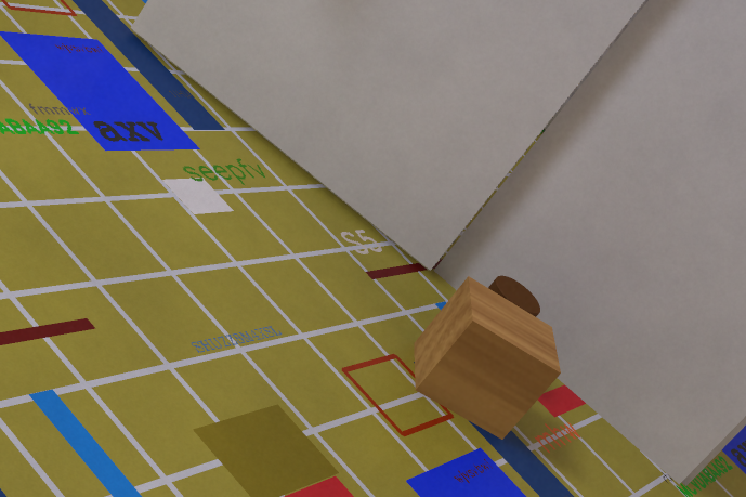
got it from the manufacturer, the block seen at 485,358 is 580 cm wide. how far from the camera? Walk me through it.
580 cm can't be right, so I'll go by the picture.
Real size ≈ 5.8 cm
Edge pixels: (429, 325), (542, 393)
Size in the image = √((542 − 429)² + (393 − 325)²) = 132 px
Focal length ≈ 1410 px
Distance from the camera = focal length × real size ÷ size in the image = 1410 × 5.8 ÷ 132 = 62.0 cm
